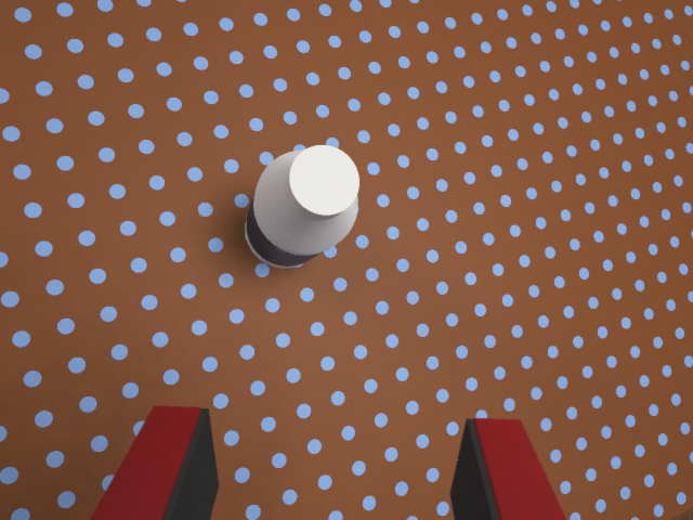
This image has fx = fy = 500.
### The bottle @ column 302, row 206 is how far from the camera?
The camera is 20.4 centimetres from the bottle @ column 302, row 206.

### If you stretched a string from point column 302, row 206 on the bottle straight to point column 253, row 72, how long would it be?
I get 17.7 centimetres.

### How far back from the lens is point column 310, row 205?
Roughly 20.5 centimetres.

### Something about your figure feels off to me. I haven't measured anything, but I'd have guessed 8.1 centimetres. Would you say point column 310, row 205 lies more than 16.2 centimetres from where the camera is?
yep

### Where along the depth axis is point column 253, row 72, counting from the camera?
33.8 centimetres from the camera.

